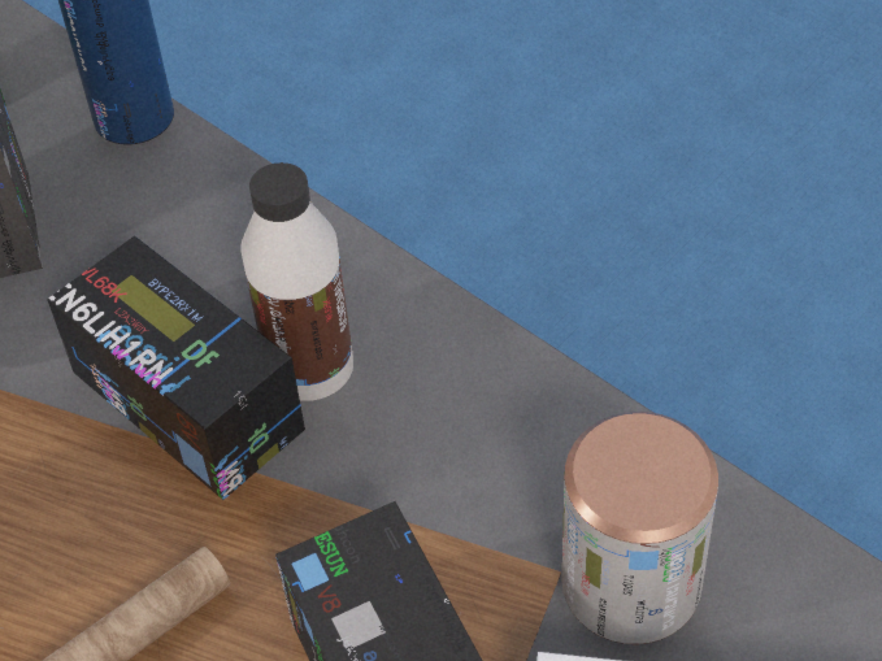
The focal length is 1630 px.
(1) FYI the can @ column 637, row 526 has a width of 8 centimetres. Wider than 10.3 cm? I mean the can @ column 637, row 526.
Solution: No
